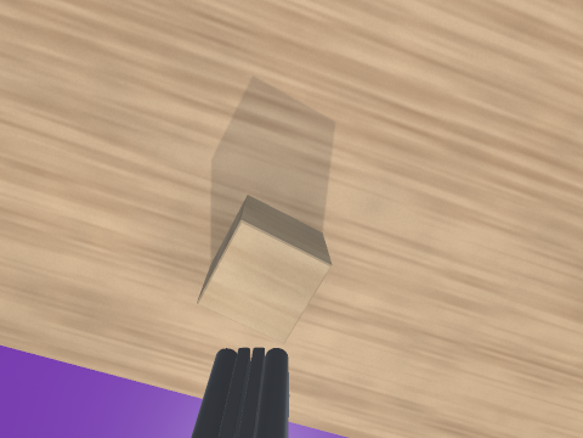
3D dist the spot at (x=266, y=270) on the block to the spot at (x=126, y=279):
86 mm.
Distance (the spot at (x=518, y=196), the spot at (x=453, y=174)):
35 mm.
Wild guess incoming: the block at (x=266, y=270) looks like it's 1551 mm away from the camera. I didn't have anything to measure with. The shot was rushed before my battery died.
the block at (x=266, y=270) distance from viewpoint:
178 mm.
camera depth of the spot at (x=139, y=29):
188 mm.
